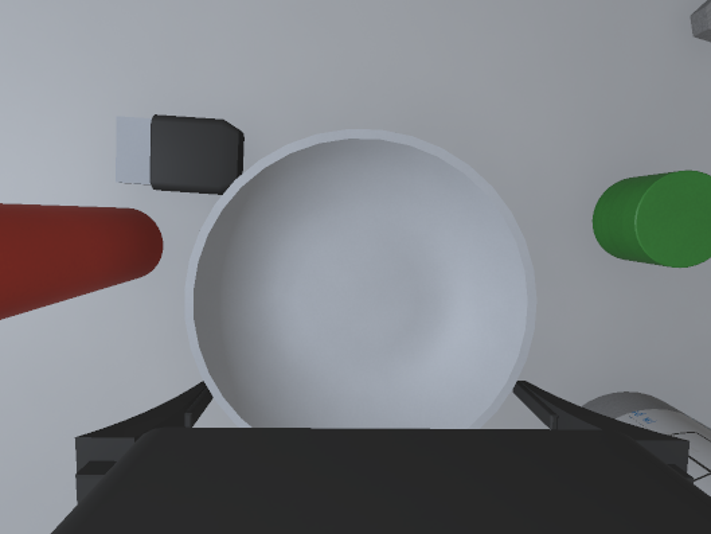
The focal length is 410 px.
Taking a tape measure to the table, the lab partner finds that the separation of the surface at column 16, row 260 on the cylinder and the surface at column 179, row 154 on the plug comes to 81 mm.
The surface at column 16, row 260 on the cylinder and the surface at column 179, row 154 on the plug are 81 mm apart.
